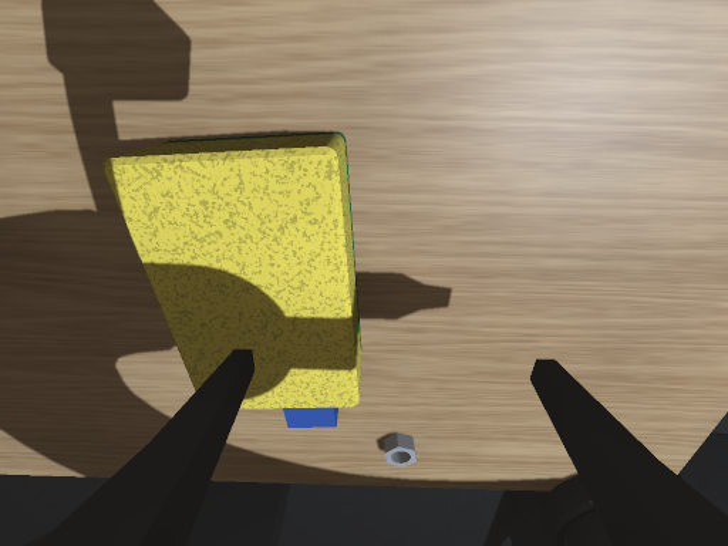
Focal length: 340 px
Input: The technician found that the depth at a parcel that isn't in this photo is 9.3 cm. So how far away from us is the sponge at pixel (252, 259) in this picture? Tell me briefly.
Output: Looks like 11.9 cm.
